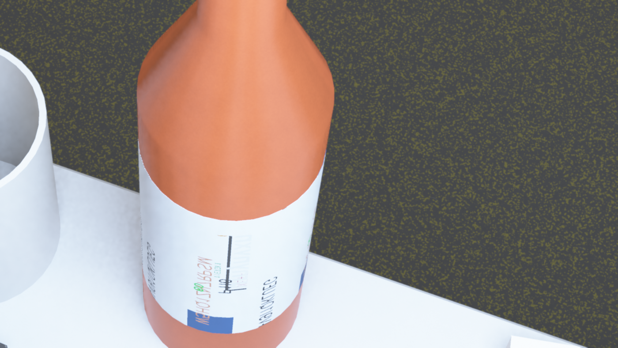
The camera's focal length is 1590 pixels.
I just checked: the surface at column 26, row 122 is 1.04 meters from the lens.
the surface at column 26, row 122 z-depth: 1.04 meters
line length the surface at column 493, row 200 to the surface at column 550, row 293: 0.17 meters
